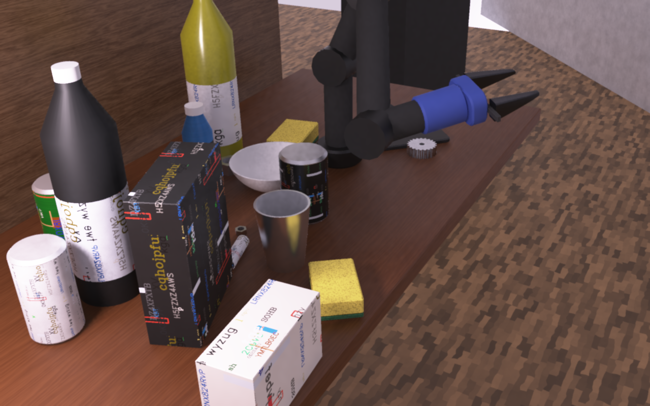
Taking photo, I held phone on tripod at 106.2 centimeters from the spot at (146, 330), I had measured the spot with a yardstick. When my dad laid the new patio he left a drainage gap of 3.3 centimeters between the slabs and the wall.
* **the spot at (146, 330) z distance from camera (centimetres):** 106.2
